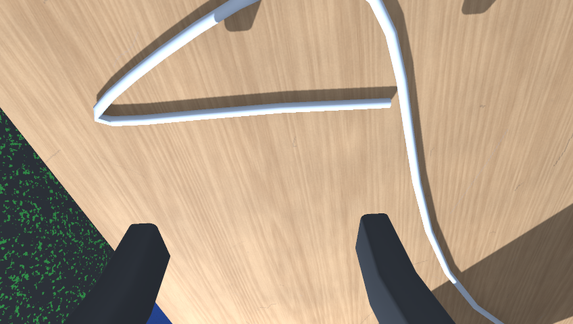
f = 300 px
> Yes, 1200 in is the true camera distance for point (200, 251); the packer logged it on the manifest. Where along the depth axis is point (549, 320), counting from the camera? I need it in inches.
Approximately 10.1 in
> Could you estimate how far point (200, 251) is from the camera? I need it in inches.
I think there's been a mix-up: it looks like 7.3 in, not 1200 in.
